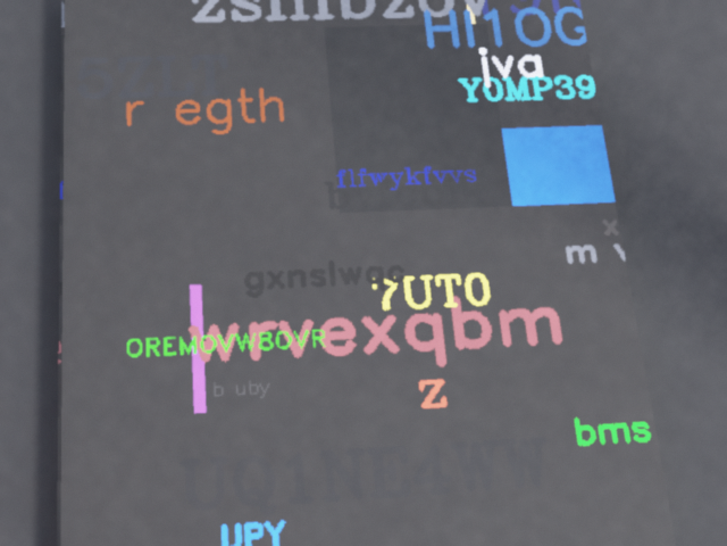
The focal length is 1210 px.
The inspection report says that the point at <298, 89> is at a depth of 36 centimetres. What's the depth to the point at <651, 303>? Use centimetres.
about 35.4 centimetres

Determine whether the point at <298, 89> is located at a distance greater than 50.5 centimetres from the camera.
nope

